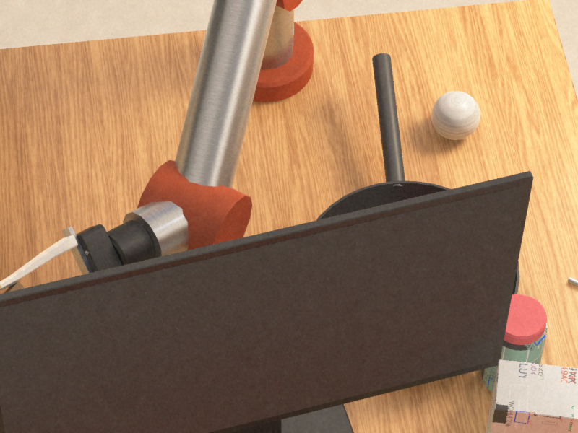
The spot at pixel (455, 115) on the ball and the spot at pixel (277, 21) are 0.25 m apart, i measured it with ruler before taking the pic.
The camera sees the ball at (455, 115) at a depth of 2.58 m.
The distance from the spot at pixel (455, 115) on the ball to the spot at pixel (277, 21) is 0.25 m.
